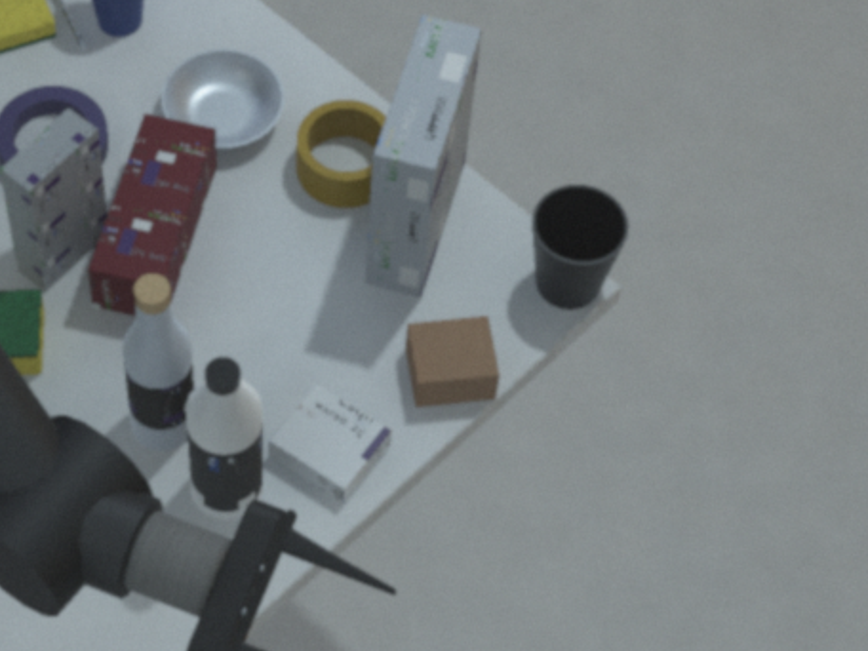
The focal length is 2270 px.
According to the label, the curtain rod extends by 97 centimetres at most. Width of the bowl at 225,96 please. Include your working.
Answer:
Distance from the camera ≈ 226.0 cm
Endpoints: (178, 67), (273, 123)
Span in pixels = sqrt((273 - 178)^2 + (123 - 67)^2) = 110 px
Actual span = distance from the camera * span in pixels / focal length = 226.0 * 110 / 2270 = 11.0 cm
